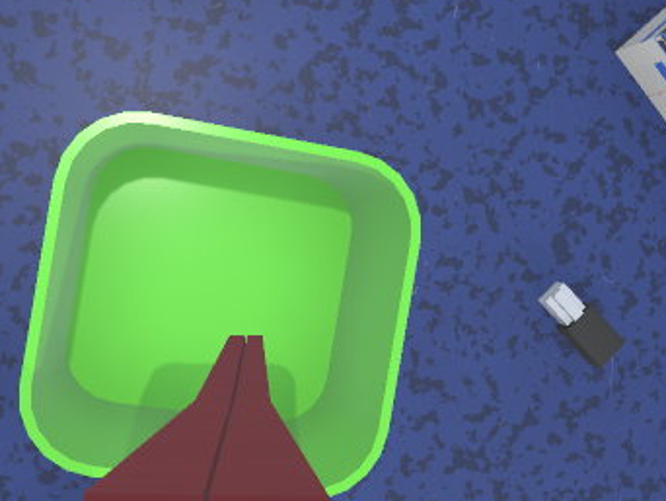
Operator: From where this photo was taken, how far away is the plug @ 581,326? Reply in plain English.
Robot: It's about 321 millimeters away.
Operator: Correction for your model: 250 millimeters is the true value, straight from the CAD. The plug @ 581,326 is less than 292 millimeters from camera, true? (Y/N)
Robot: Y
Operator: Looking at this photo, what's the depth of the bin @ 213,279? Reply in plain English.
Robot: It's 228 millimeters away.
